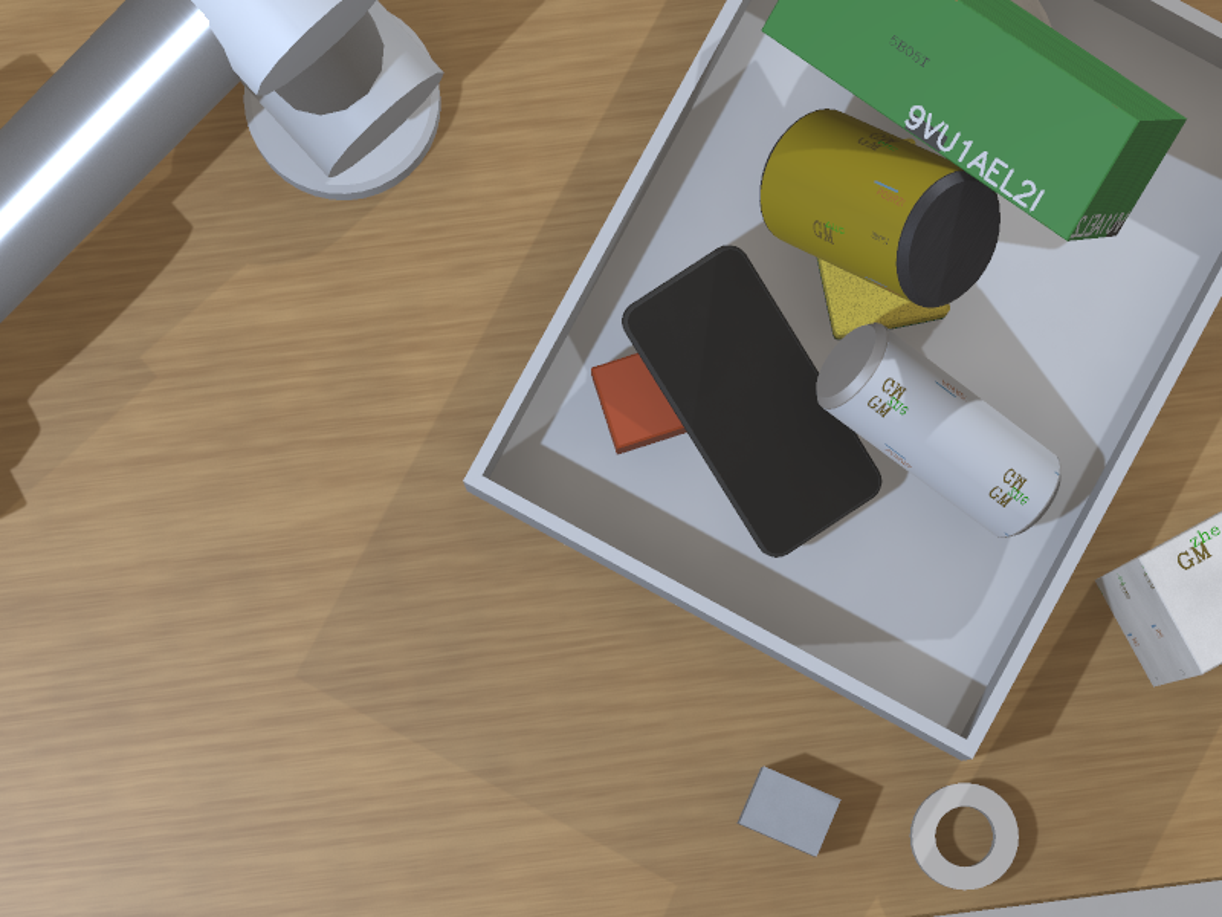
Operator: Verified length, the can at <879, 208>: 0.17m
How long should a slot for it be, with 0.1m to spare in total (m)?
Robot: 0.27m.
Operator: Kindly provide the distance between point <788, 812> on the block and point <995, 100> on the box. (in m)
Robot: 0.52m.
